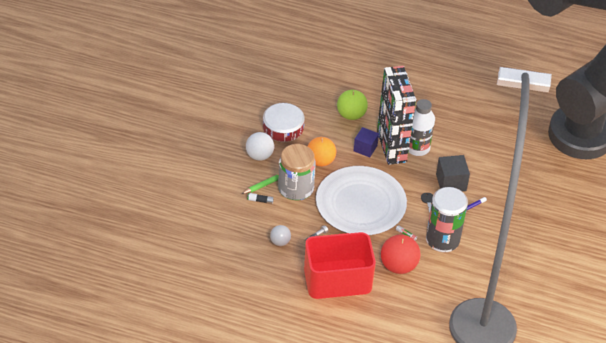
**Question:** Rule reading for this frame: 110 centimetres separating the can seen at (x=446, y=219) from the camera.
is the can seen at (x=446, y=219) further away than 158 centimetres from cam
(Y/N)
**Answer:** N

